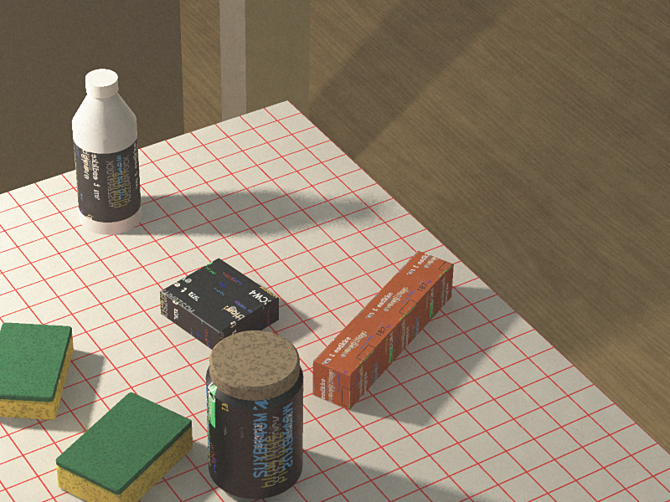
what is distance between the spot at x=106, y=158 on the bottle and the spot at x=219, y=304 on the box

0.19m

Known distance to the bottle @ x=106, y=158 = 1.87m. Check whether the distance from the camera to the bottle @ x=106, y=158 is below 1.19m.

no

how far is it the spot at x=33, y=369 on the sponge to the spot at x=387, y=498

0.33m

